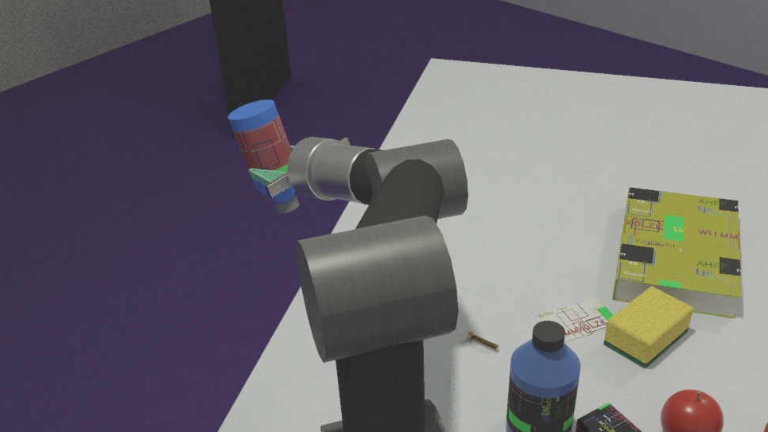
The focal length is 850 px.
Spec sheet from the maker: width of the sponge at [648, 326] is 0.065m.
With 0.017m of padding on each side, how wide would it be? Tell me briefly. It works out to 0.099m.
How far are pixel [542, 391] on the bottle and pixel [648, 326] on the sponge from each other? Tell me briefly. It comes to 0.208m.
